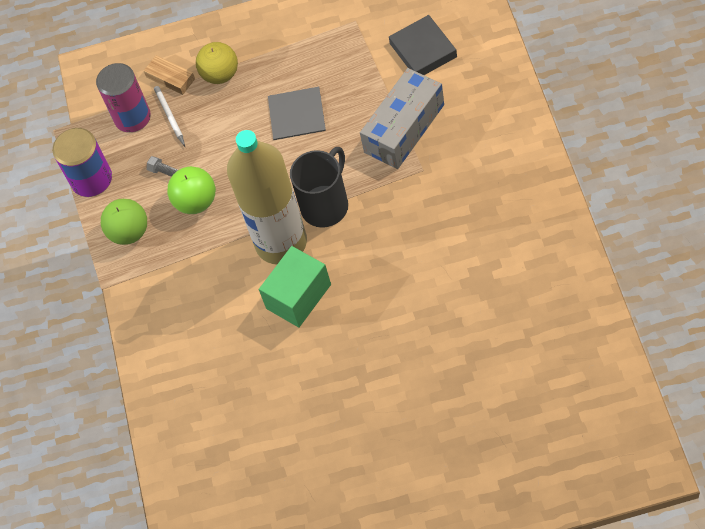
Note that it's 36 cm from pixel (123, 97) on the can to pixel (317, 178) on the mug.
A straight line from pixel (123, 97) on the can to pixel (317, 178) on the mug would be 36 cm long.
